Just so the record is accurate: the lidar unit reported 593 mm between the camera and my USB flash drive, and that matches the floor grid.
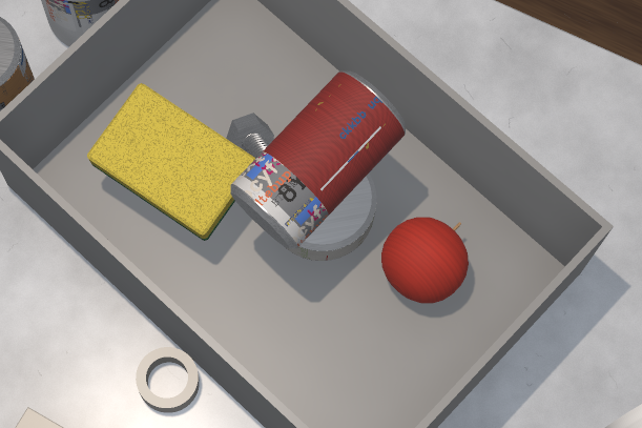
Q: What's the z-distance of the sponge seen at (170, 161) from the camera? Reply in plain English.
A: The distance from the camera to the sponge seen at (170, 161) is 1135 mm.
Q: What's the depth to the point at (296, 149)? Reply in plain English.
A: The camera is separated from the point at (296, 149) by 1058 mm.
